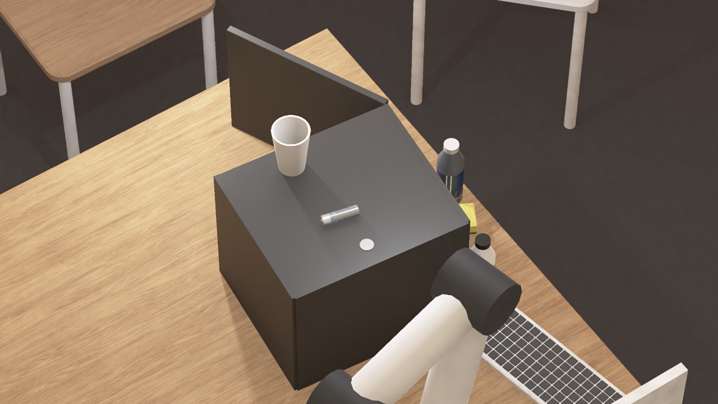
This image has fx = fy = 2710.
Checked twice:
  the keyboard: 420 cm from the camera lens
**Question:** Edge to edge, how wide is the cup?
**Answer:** 5 cm

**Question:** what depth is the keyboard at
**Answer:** 420 cm

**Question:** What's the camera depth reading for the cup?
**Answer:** 413 cm

